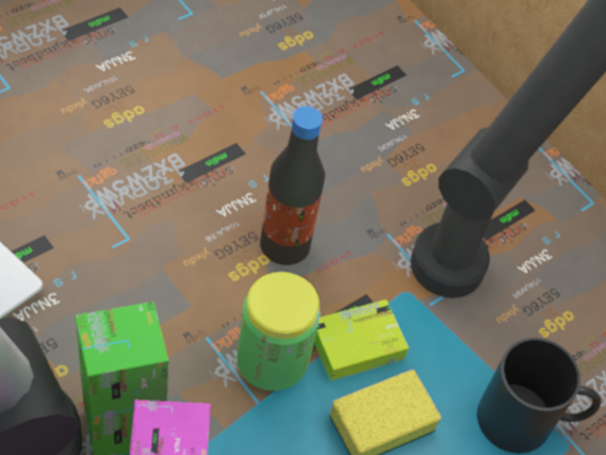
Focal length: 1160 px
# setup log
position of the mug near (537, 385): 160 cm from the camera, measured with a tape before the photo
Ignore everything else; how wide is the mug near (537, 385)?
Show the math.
Depth ≈ 160.0 cm (as stated)
Edges: (481, 430), (575, 363)
Size in the image = √((575 - 481)² + (430 - 363)²) = 115 px
Actual size = depth · size in the image / focal length = 160.0 · 115 / 1160 = 15.9 cm
